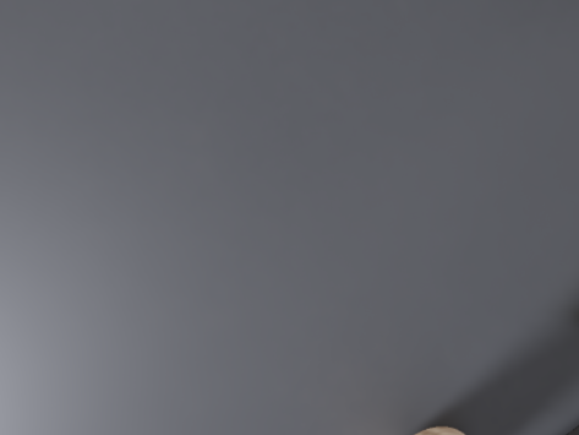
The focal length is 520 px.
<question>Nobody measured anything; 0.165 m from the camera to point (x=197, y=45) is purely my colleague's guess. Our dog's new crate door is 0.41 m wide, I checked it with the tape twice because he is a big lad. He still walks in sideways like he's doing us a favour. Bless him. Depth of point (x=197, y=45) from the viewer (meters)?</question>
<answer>0.156 m</answer>
